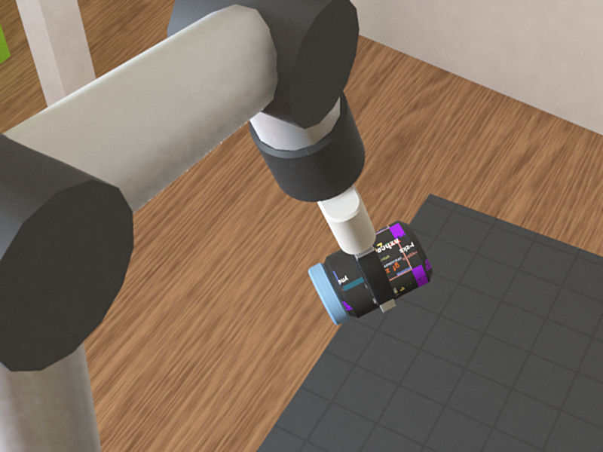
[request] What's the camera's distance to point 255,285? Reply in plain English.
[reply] I'd estimate 2.36 m.
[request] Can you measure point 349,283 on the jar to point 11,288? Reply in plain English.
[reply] Estimated: 0.475 m.
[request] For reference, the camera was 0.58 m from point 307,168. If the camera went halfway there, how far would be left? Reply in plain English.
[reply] That comes to 0.29 m.
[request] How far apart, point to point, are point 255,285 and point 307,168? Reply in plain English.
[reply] It comes to 1.793 m.
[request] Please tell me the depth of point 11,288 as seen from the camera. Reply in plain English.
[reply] 0.306 m from the camera.
